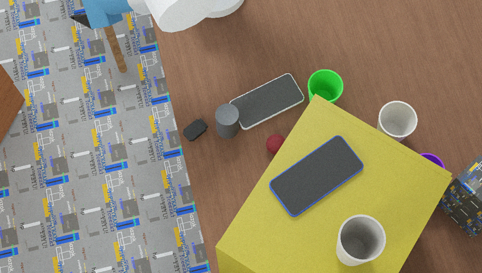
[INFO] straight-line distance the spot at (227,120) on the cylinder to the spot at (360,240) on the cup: 39.3 centimetres
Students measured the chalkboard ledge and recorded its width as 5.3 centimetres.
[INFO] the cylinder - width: 4.3 centimetres
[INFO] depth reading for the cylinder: 140.7 centimetres
